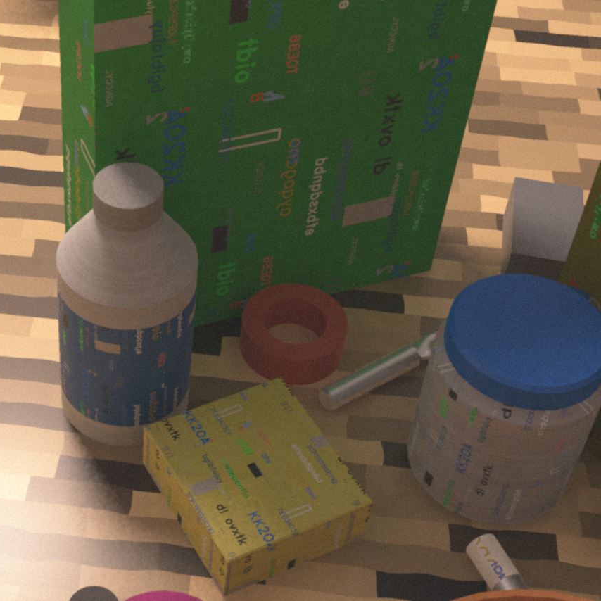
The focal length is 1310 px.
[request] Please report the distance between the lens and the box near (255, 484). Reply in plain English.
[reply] The range from the camera to the box near (255, 484) is 0.583 meters.
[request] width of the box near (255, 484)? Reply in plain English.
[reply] For the box near (255, 484), the width is 0.077 meters.
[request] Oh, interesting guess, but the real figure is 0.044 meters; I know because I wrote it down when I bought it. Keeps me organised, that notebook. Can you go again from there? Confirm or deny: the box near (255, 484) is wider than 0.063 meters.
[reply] no
